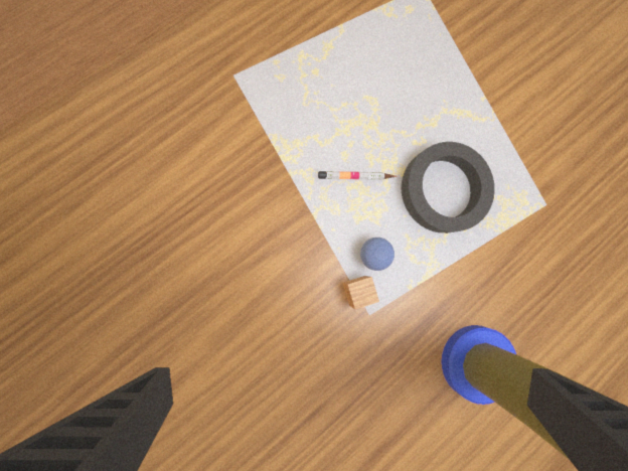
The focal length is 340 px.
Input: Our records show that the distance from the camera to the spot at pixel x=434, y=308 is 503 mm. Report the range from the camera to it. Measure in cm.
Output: Based on your figure, 50.3 cm.
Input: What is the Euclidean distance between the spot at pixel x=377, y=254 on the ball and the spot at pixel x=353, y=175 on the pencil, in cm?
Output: 12.1 cm
